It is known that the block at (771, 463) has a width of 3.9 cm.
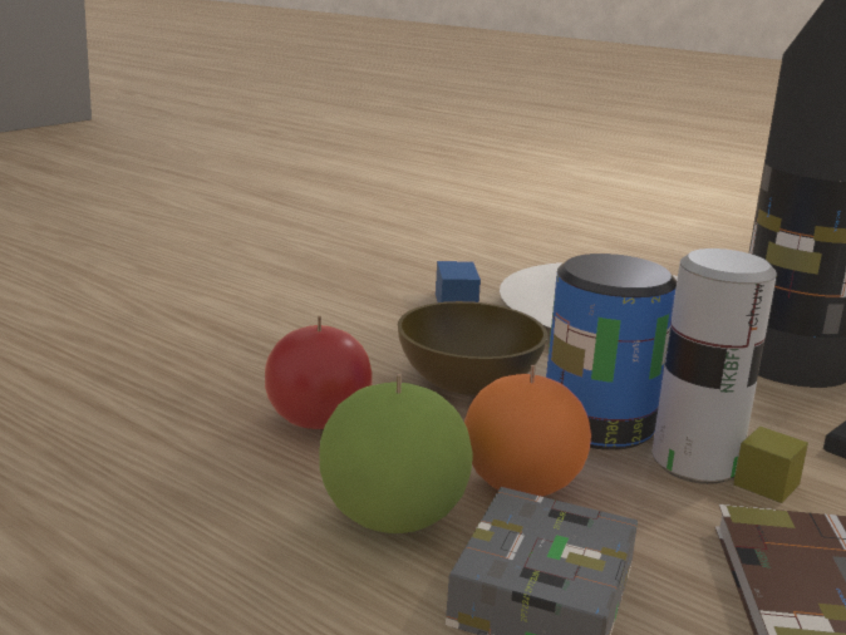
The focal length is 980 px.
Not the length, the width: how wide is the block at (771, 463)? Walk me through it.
Actual span = 3.9 cm (given)
No estimate is needed, so the answer is 3.9 cm.
